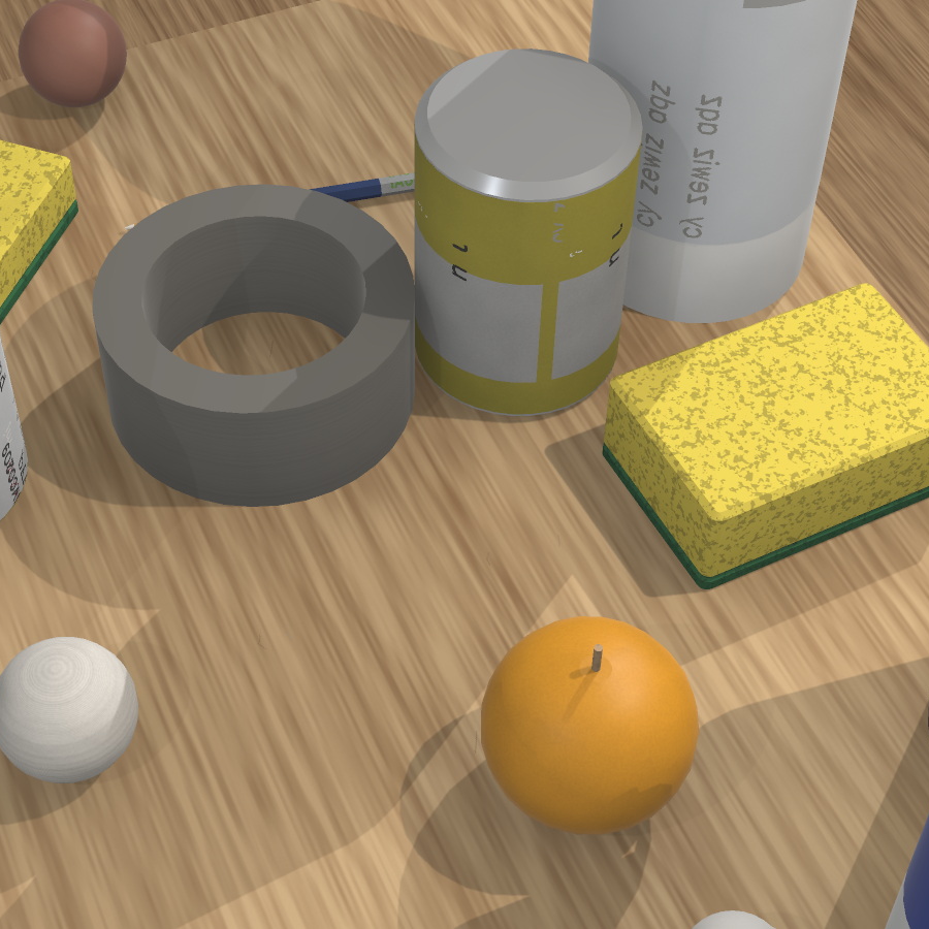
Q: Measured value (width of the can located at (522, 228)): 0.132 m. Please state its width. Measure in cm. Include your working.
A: Physical size ~ 13.2 cm (your figure)
Answer: 13.2 cm
